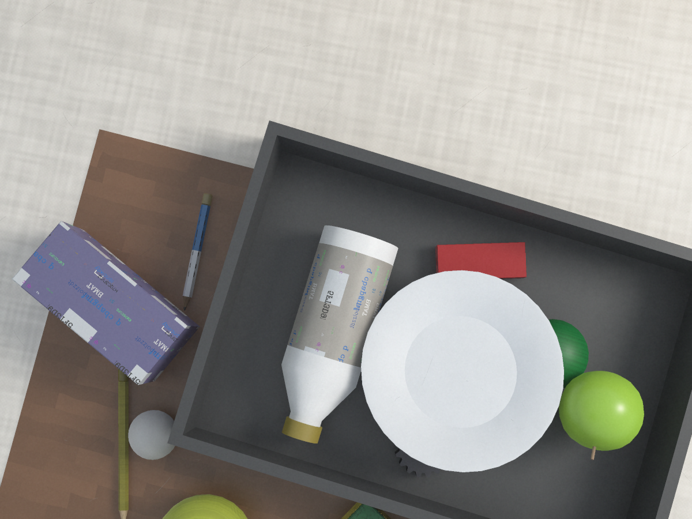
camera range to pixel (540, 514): 88 cm
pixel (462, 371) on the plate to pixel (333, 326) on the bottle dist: 10.8 cm
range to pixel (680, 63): 91.2 cm
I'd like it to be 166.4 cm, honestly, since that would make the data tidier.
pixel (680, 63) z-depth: 91.2 cm
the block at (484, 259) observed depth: 87.7 cm
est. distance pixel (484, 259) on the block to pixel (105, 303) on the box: 30.5 cm
